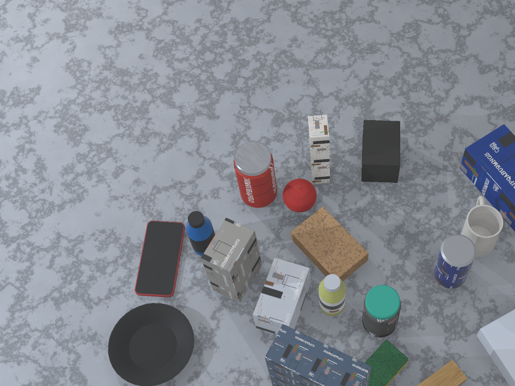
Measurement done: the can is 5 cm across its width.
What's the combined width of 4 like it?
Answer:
20 cm
